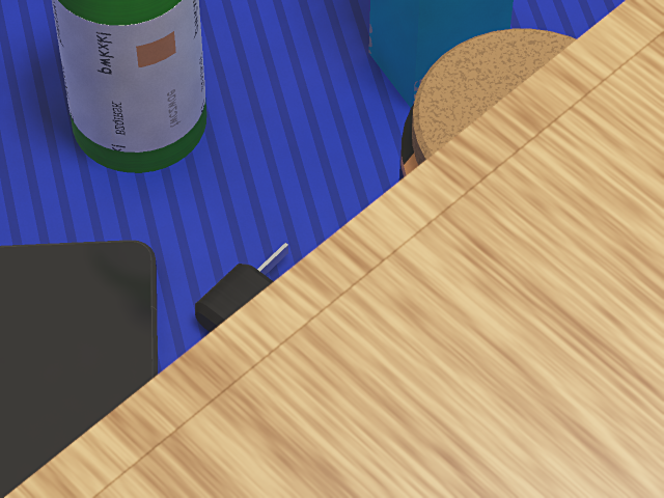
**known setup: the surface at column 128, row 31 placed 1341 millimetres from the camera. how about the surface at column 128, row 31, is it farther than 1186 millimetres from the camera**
Yes

